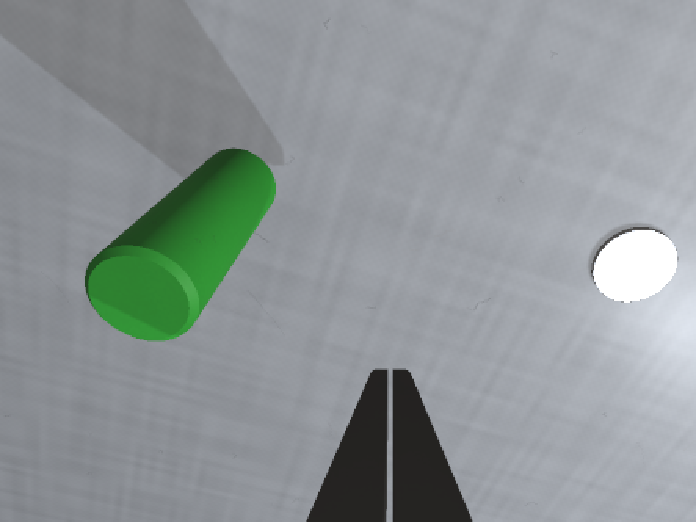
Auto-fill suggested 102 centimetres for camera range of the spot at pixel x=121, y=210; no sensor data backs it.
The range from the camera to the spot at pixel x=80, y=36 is 15 centimetres.
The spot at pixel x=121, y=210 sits 17 centimetres from the camera.
